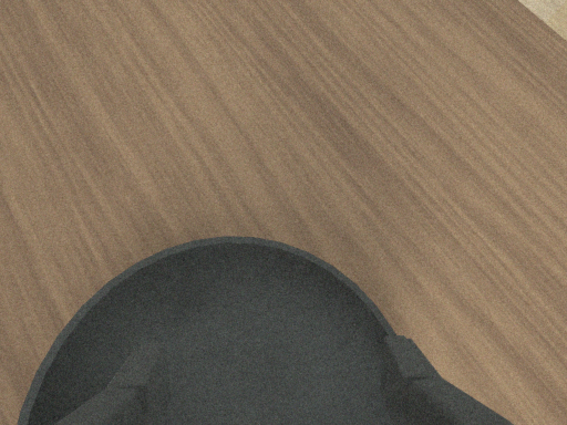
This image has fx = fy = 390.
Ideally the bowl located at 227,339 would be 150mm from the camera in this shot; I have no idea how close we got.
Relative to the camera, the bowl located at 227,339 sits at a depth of 171mm.
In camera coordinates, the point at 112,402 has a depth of 105mm.
